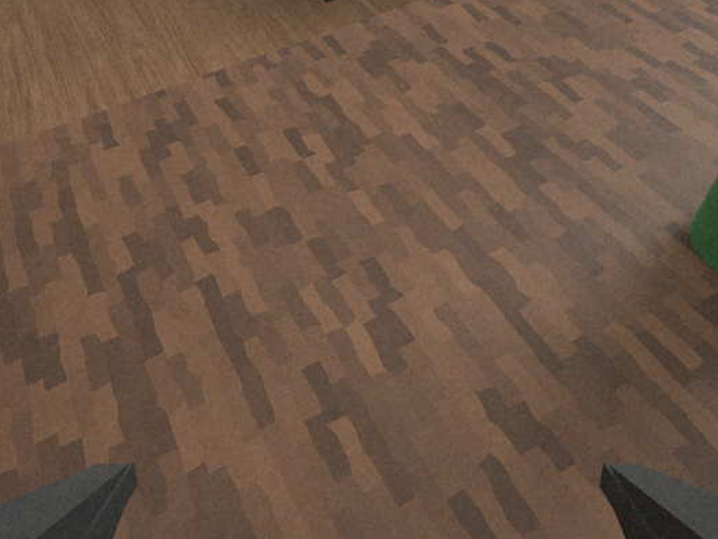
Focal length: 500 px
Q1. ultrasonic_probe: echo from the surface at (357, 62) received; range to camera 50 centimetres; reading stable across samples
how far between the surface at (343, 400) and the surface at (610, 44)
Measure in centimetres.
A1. about 44.2 cm

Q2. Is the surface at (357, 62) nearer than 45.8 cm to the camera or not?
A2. nope

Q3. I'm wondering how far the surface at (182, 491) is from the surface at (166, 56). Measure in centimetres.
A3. about 239 cm

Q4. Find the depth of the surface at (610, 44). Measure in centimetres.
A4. about 49.9 cm

